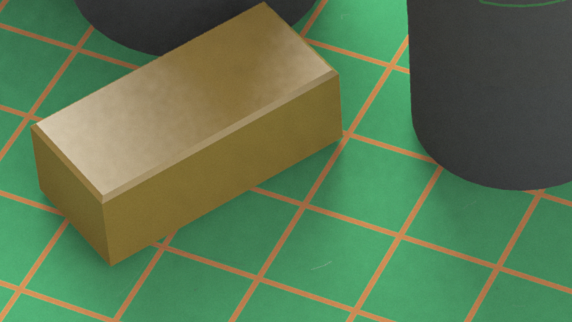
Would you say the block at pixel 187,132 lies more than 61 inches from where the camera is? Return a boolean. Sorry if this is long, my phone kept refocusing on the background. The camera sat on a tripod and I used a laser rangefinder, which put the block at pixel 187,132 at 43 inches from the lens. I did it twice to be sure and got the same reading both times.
False.
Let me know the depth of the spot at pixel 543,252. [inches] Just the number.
43.1
